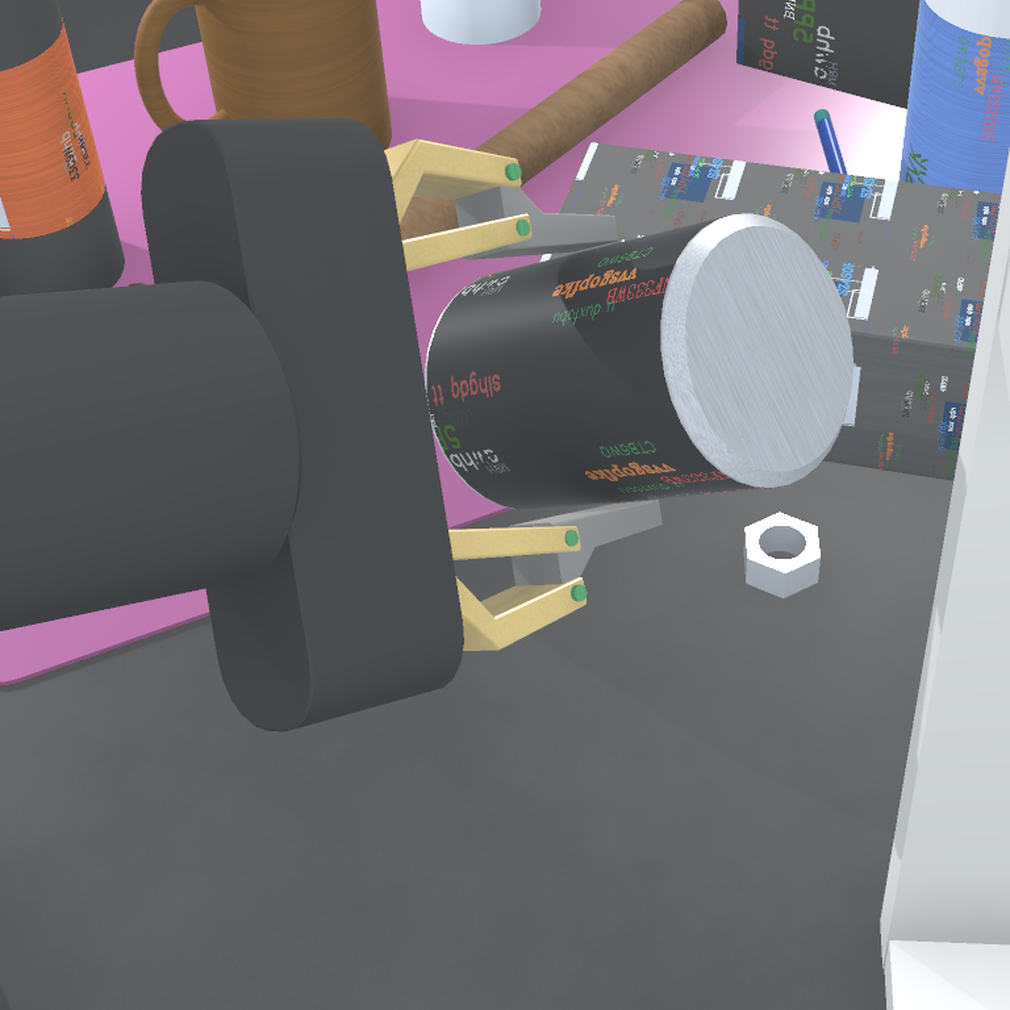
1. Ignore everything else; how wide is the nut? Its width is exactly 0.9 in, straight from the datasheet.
0.9 in.
